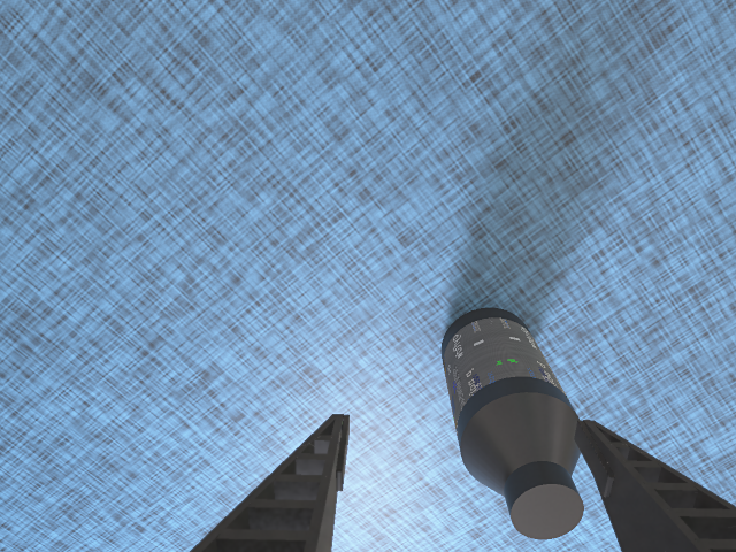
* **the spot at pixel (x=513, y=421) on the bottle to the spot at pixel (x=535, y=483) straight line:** 30 millimeters
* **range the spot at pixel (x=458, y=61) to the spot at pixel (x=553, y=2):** 55 millimeters
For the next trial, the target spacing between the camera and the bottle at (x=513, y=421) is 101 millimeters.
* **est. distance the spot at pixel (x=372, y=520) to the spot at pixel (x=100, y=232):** 279 millimeters
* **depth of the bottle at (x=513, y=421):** 222 millimeters
